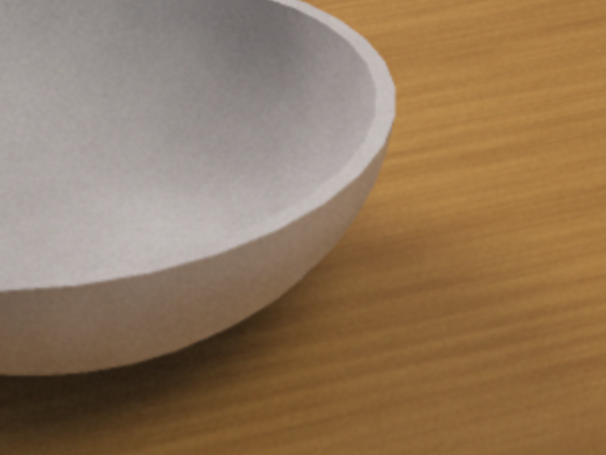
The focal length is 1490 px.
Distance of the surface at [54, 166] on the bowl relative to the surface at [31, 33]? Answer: 27 mm
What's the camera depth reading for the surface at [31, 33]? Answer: 286 mm
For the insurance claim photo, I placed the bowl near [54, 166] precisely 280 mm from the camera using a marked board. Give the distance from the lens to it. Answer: 280 mm
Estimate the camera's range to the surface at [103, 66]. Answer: 287 mm
